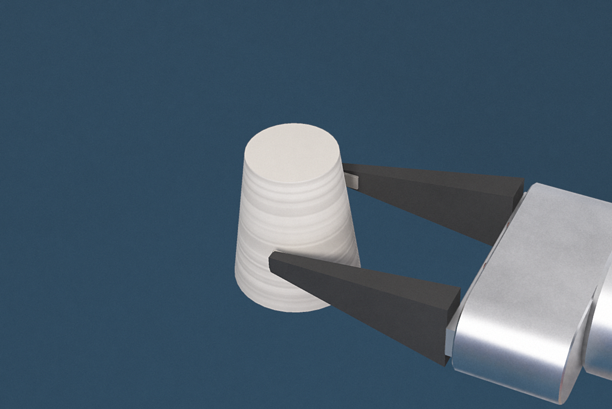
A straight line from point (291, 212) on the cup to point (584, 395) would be 165cm long.
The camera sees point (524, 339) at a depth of 64cm.
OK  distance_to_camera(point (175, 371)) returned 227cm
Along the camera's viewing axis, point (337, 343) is 233cm out.
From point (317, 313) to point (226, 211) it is 32cm.
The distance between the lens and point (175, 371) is 227cm.
